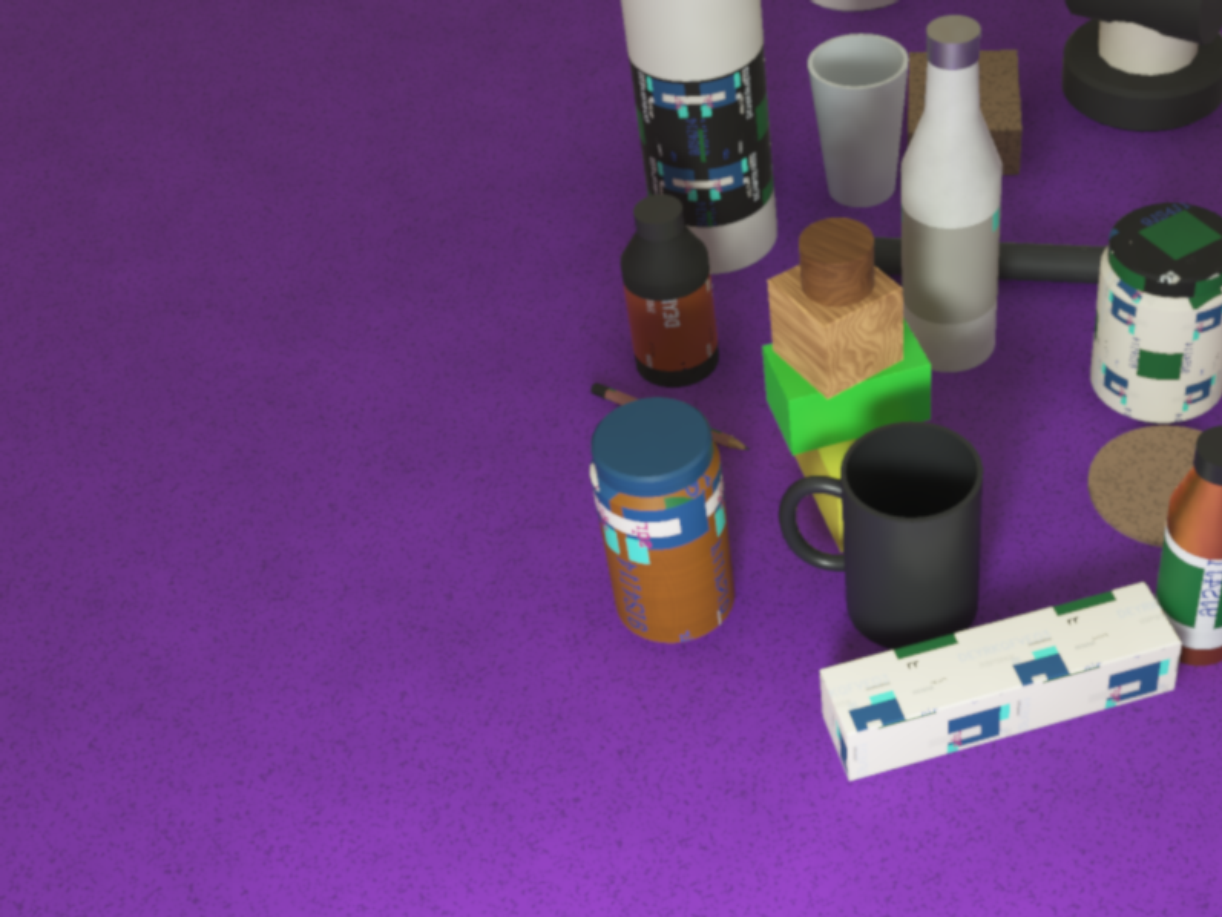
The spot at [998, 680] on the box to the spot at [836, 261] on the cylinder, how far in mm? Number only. 236
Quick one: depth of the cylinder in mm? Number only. 929
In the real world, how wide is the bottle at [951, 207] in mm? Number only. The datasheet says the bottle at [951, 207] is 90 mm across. 90
